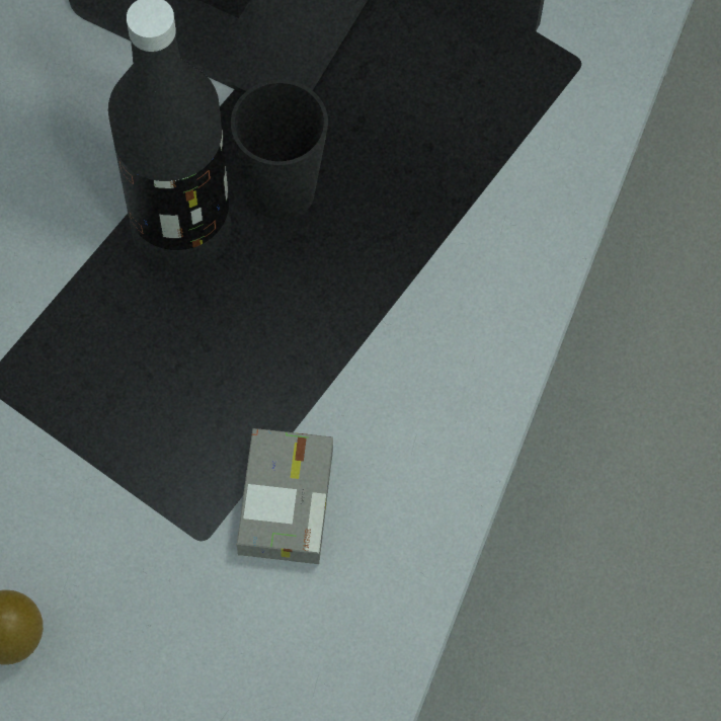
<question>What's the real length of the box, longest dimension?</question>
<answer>0.09 m.</answer>
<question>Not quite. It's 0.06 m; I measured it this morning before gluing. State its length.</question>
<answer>0.06 m.</answer>
